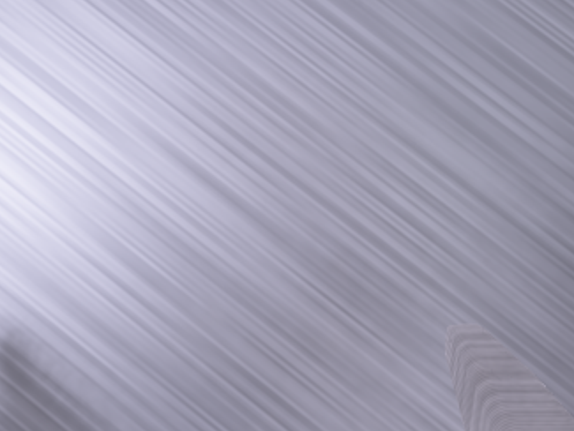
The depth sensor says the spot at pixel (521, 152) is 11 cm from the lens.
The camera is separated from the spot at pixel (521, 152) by 11 cm.
